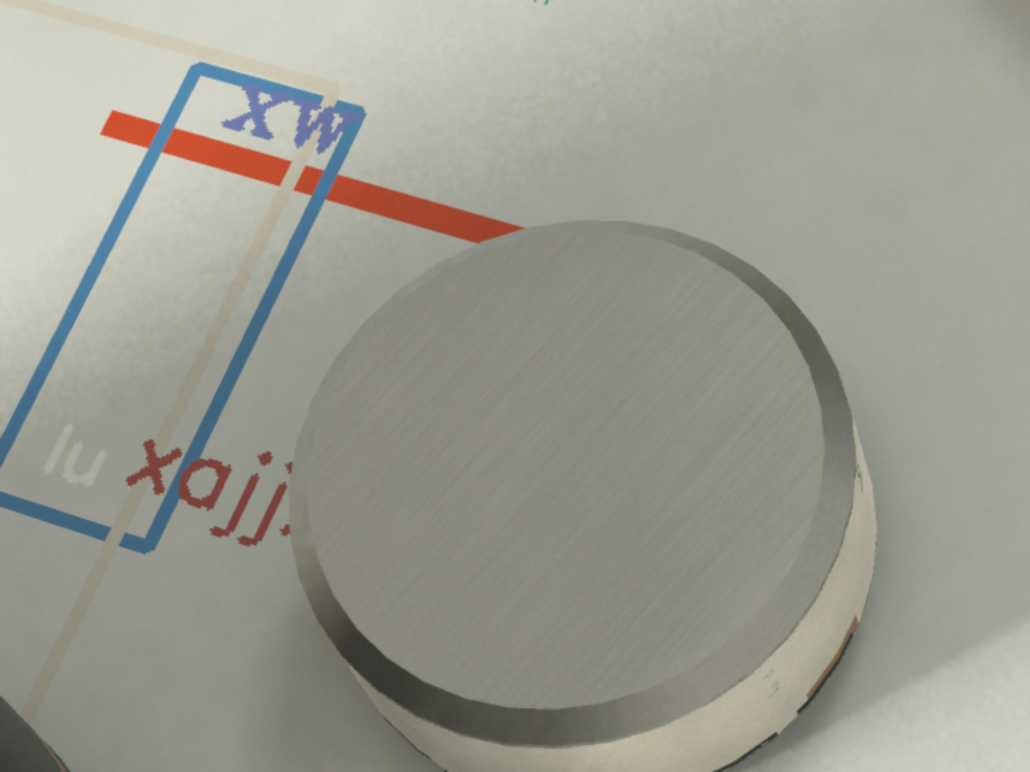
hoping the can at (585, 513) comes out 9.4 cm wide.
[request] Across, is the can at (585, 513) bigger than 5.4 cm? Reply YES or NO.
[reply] YES
